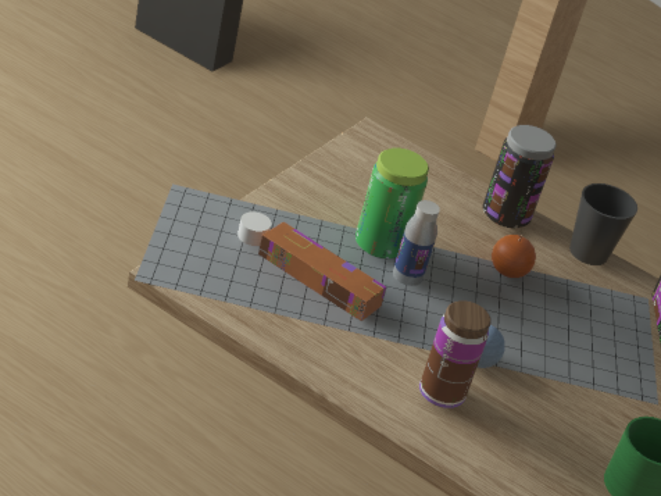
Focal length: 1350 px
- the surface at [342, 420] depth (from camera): 1.64 m
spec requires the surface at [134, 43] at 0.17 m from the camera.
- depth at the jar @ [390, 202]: 1.81 m
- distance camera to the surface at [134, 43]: 3.39 m
